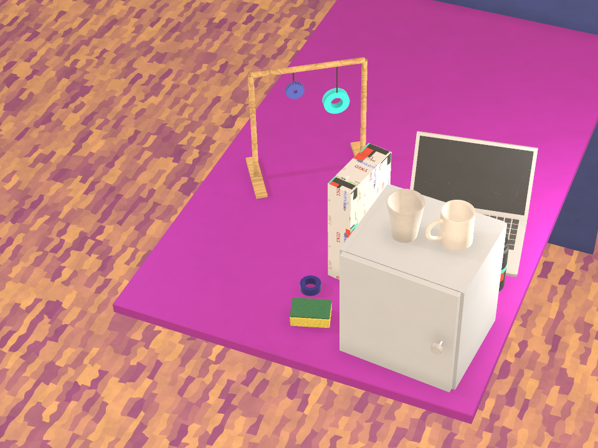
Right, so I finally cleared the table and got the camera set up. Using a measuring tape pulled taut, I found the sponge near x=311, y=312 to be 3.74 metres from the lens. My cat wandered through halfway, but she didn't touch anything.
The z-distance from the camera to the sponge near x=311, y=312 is 3.74 metres.
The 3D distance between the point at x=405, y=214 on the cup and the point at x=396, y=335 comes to 0.36 metres.
